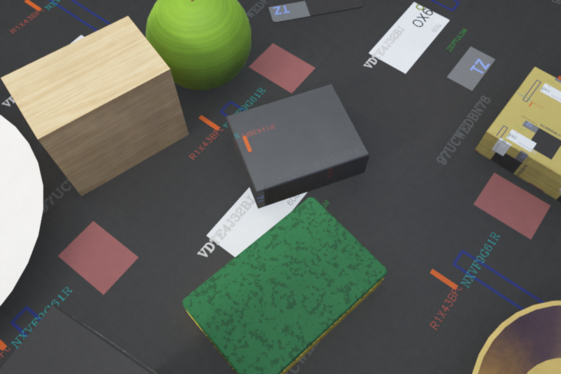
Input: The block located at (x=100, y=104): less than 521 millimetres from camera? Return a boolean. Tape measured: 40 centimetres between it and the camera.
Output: true
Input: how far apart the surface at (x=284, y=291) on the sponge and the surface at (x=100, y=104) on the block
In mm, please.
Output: 202 millimetres
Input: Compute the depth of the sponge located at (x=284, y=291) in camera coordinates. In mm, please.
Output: 399 millimetres from the camera.
